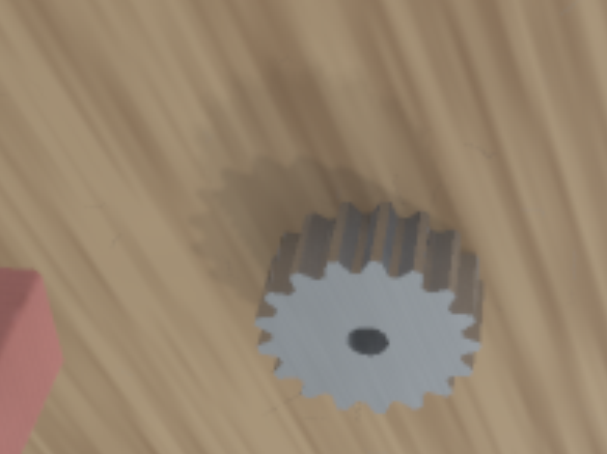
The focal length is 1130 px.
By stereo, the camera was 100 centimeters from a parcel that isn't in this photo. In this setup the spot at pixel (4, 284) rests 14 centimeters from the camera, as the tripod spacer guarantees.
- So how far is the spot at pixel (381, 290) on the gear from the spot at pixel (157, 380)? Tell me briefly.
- 7.1 centimeters
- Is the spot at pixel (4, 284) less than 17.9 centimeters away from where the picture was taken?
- Yes.
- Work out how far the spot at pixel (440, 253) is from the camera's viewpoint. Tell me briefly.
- Depth: 21.2 centimeters.
